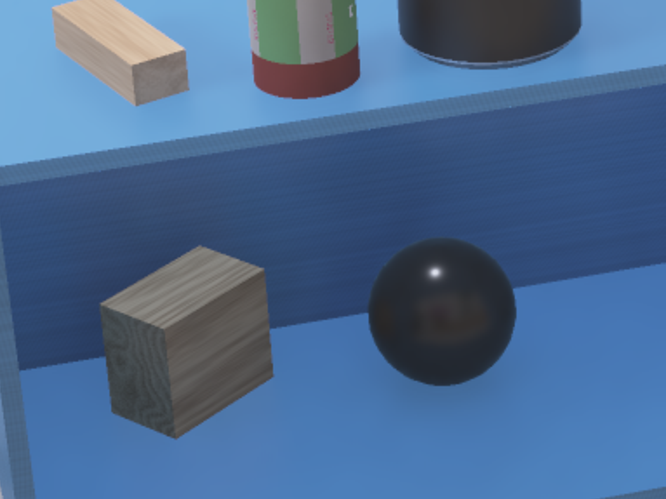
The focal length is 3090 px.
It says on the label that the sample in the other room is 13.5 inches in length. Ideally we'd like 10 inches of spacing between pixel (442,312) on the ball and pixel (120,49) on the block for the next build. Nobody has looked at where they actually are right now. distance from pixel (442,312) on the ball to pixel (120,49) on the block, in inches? roughly 8.5 inches
